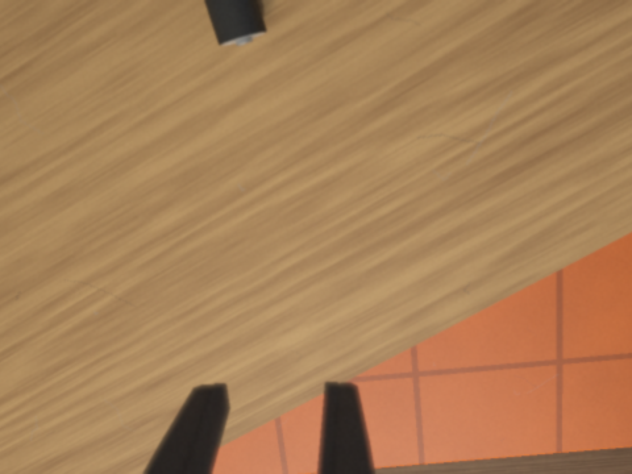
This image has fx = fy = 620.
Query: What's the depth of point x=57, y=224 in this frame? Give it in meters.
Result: 0.204 m
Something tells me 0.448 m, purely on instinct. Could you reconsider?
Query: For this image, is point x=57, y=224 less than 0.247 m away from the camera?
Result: Yes
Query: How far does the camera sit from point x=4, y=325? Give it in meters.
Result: 0.215 m
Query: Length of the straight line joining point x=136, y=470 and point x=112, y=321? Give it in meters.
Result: 0.059 m
